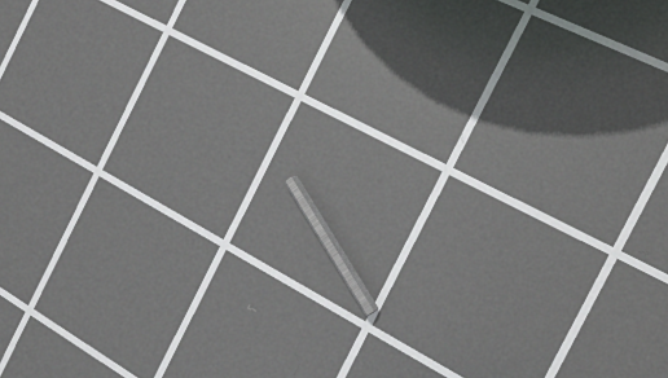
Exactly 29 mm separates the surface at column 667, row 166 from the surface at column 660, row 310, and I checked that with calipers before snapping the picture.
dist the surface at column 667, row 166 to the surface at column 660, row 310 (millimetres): 29
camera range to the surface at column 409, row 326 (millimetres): 128
